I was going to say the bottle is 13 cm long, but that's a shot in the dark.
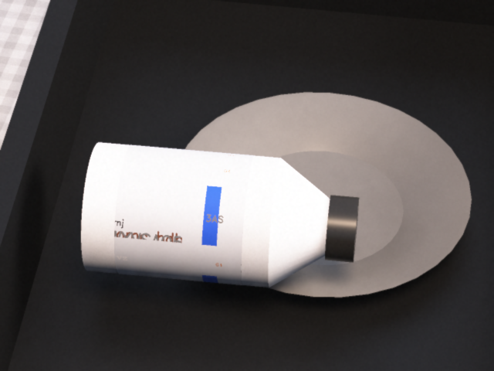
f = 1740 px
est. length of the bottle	12.3 cm
